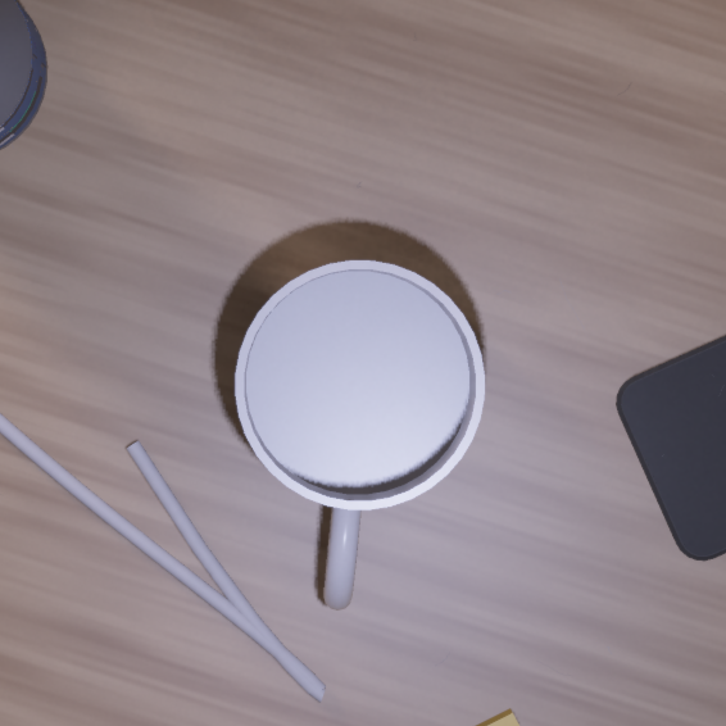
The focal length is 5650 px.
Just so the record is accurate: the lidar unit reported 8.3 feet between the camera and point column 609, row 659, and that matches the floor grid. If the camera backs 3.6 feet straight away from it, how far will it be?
That comes to 11.9 feet.
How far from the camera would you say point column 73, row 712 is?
Measured from the camera, point column 73, row 712 is 8.3 feet away.
